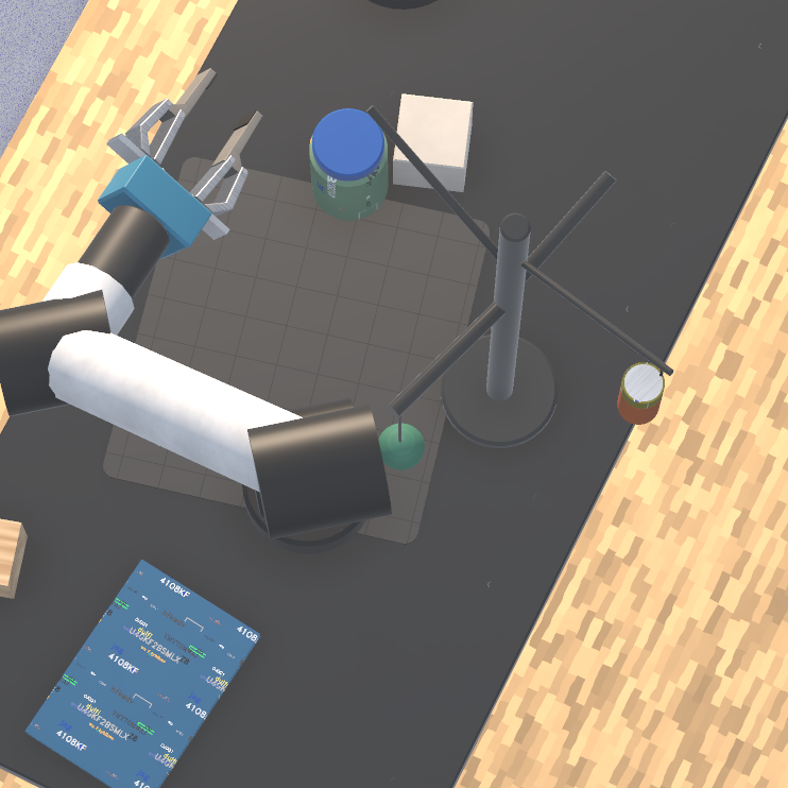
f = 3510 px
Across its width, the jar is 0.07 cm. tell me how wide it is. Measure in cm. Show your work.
0.07 cm can't be right, so I'll go by the picture.
Distance ≈ 307.1 cm
Opposite edges: (310, 164), (387, 164)
Apparent size = 387 - 310 = 77 px
Real size = distance * apparent size / focal length = 307.1 * 77 / 3510 = 6.7 cm
